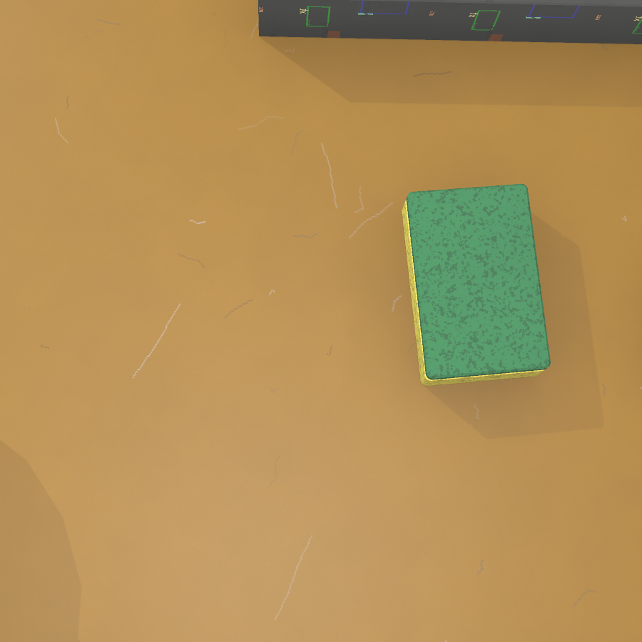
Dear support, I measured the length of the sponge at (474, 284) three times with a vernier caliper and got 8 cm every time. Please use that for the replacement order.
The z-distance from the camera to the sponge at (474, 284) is 49 cm.
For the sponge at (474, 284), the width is 5 cm.
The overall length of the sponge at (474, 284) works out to 8 cm.
